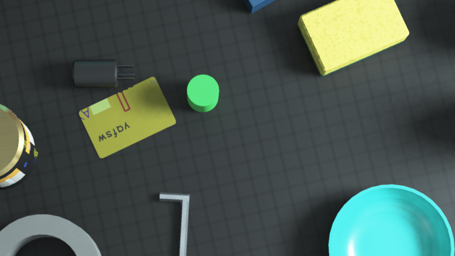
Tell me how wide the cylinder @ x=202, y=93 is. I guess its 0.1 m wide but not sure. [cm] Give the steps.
Distance ≈ 126.5 cm
Endpoints: (187, 93), (218, 93)
Size in the image = 218 - 187 = 31 px
Focal length ≈ 1280 px
Real size = distance · size in the image / focal length = 126.5 · 31 / 1280 = 3.1 cm
